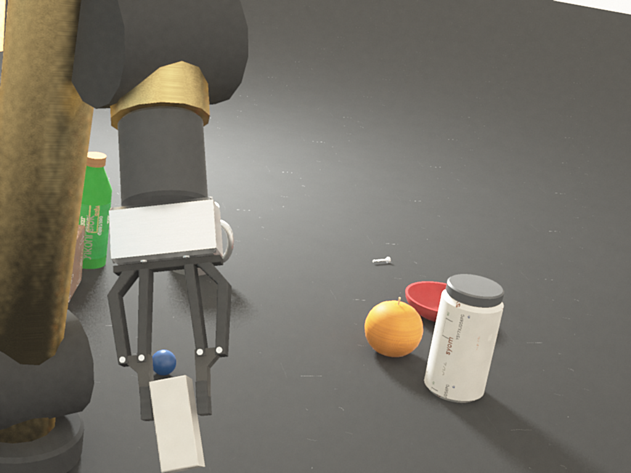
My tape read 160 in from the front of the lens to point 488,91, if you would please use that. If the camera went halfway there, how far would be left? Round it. 80 in
